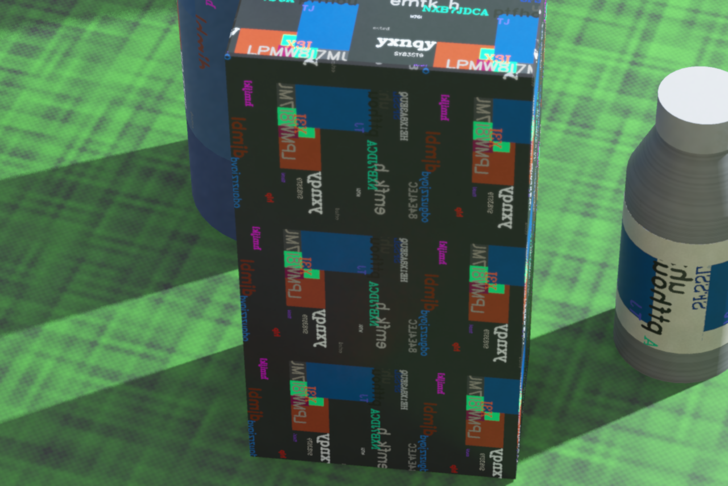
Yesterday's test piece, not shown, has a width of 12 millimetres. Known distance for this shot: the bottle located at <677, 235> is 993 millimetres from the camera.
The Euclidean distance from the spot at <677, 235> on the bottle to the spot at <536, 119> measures 105 millimetres.
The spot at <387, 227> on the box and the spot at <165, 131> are 278 millimetres apart.
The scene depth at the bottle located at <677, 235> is 993 millimetres.
